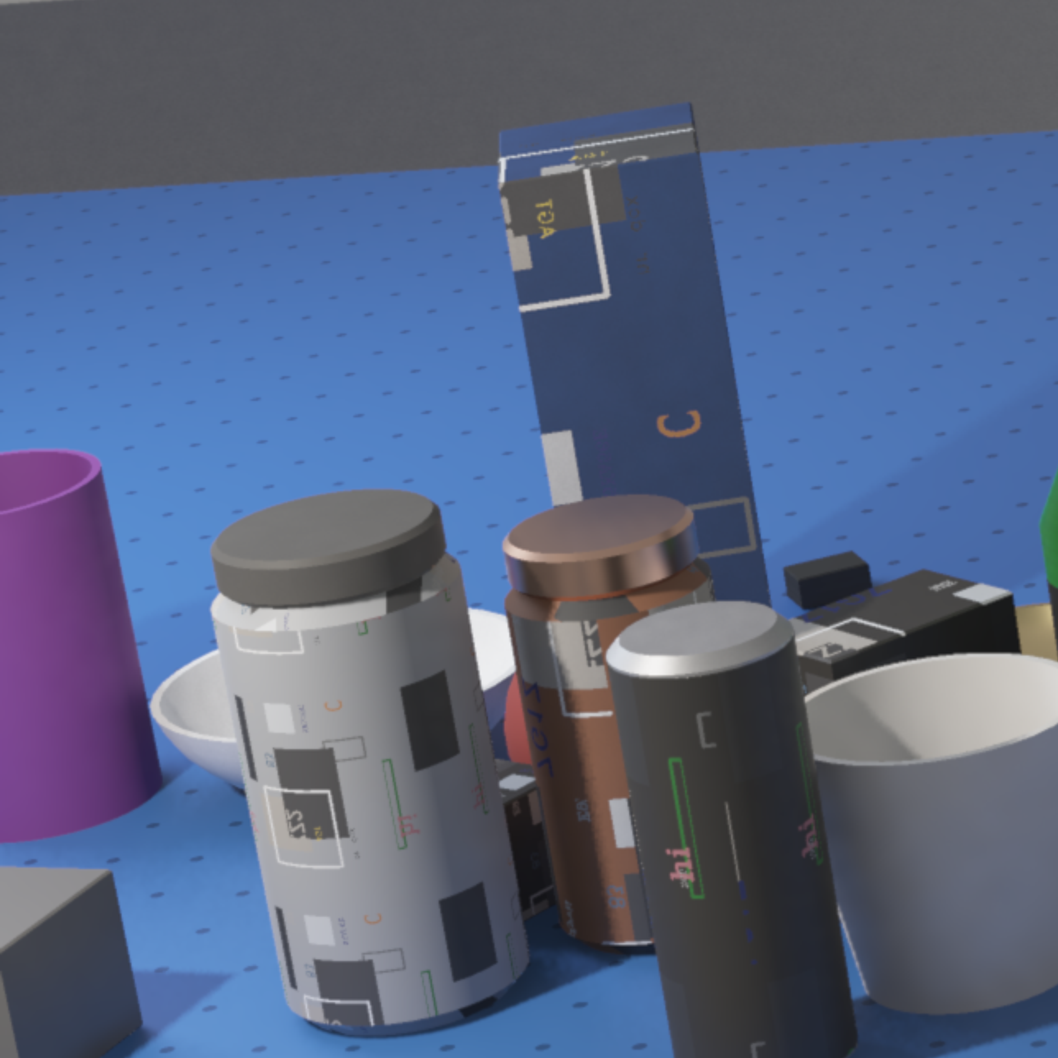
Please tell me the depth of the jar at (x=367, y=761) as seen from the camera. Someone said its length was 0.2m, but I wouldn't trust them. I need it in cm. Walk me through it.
Physical size ≈ 16.2 cm
Endpoints: (317, 494), (420, 1028)
Size in the image = √((420 - 317)² + (1028 - 494)²) = 544 px
Focal length ≈ 5600 px
Distance from the camera = focal length × physical size / size in the image = 5600 × 16.2 / 544 = 166.8 cm
